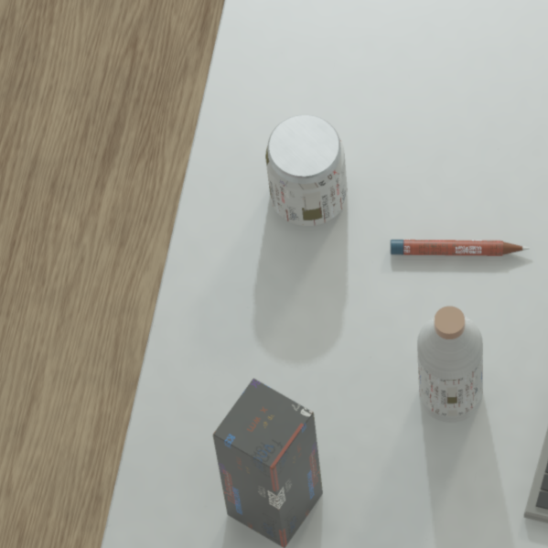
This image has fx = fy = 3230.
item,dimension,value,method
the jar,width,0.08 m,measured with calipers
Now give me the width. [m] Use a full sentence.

Width-wise, the jar comes in at 0.08 m.

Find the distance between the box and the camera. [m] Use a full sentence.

In camera coordinates, the box has a depth of 3.06 m.

